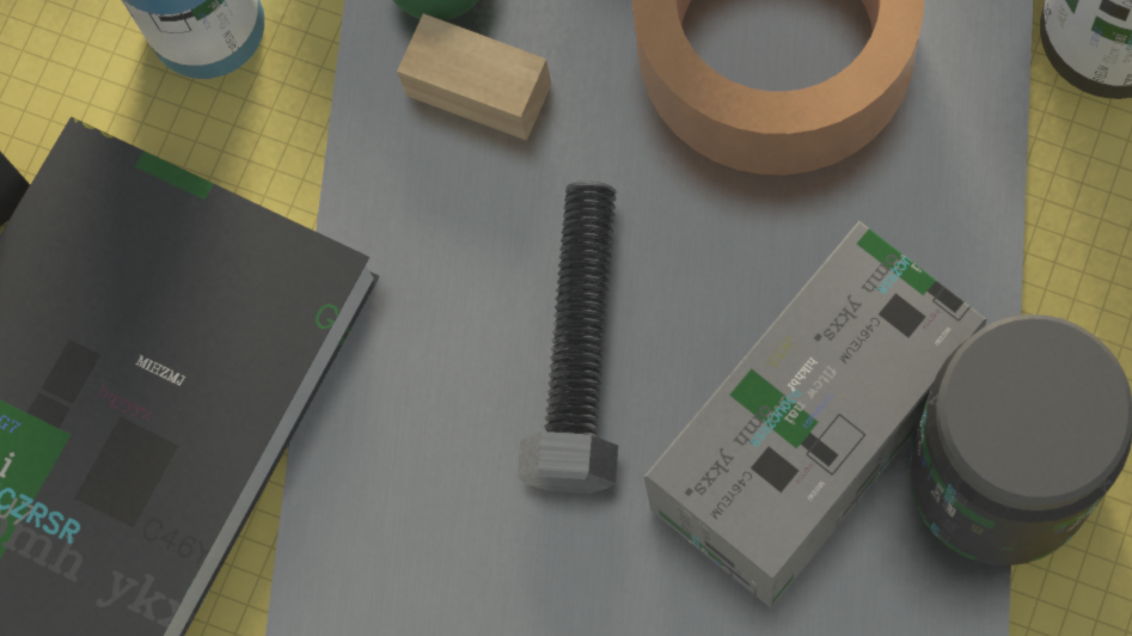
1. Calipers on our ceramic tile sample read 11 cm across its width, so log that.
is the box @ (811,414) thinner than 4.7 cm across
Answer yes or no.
no
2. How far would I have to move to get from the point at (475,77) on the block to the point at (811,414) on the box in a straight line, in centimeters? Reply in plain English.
Approximately 19 cm.
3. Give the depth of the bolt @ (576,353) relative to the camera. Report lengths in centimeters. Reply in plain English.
88.5 cm.
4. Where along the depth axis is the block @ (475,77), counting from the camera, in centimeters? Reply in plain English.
About 91.2 cm from the camera.
